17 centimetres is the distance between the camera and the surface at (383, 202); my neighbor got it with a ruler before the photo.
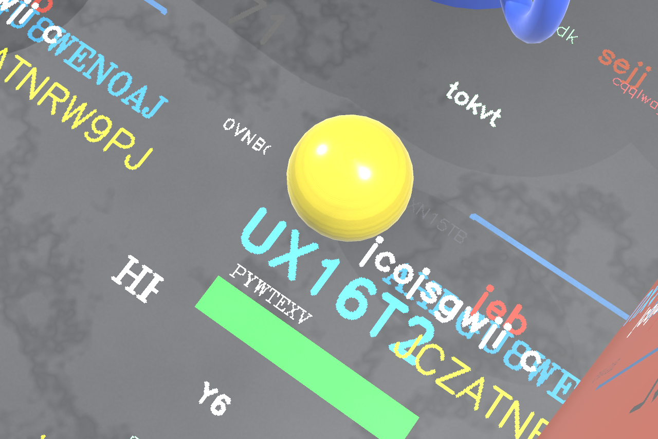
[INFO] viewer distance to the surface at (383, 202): 17 centimetres
